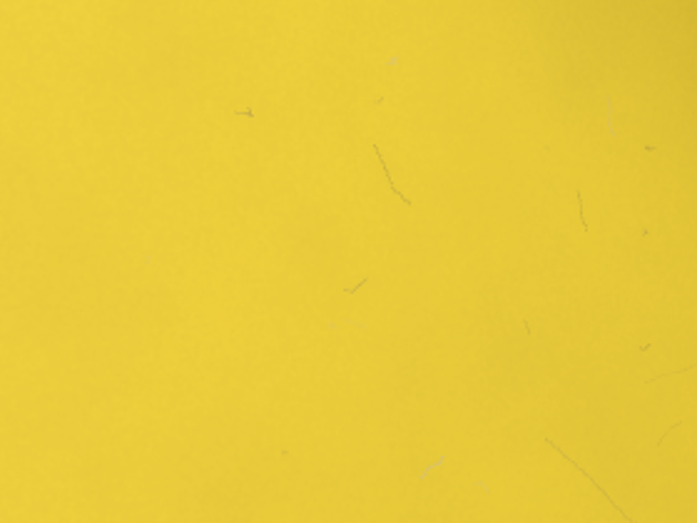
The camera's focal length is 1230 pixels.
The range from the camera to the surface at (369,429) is 6.2 inches.
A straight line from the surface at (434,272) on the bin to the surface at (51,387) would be 2 inches long.
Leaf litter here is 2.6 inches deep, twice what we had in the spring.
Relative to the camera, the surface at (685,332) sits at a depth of 6.8 inches.
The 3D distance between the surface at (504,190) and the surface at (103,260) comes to 2.1 inches.
